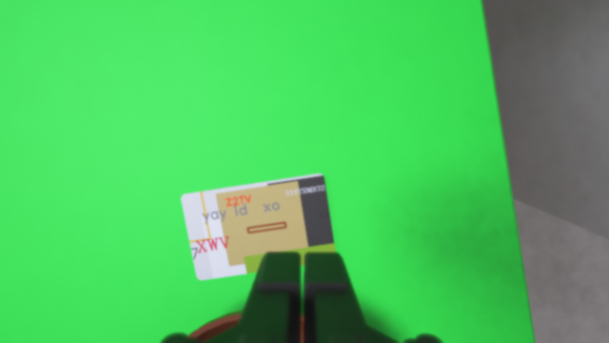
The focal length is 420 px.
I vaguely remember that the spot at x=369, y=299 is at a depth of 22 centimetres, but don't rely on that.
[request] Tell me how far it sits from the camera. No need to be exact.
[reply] 26 centimetres.
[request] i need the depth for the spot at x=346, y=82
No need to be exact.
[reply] 24 centimetres.
